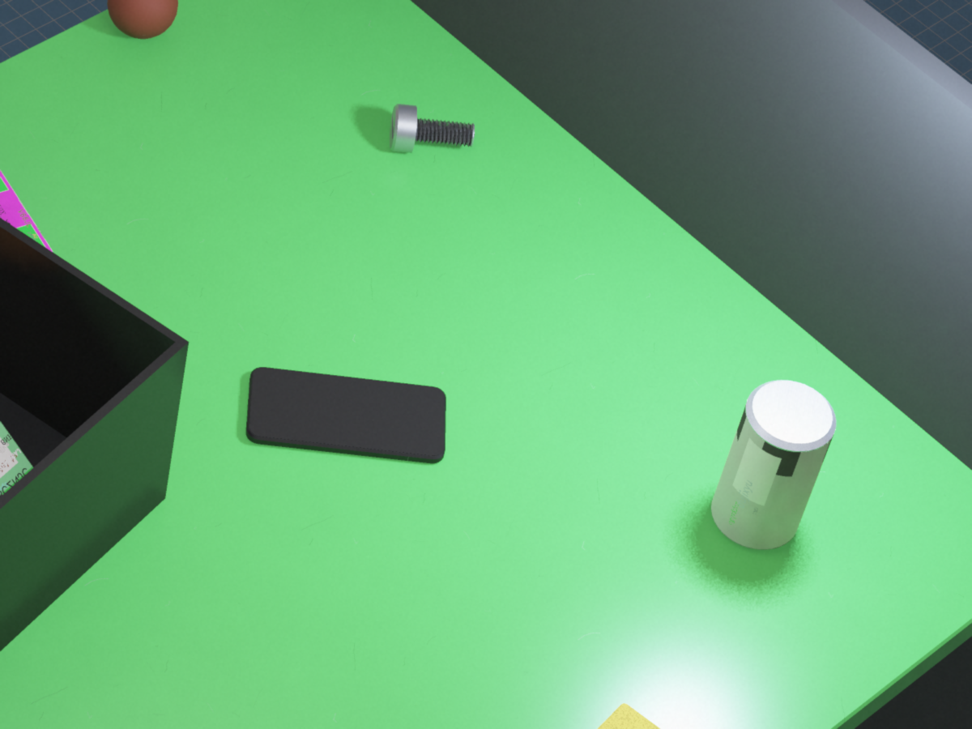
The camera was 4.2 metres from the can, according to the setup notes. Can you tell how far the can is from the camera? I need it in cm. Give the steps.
Distance ≈ 420.0 cm (given)
So the depth is 420.0 cm.
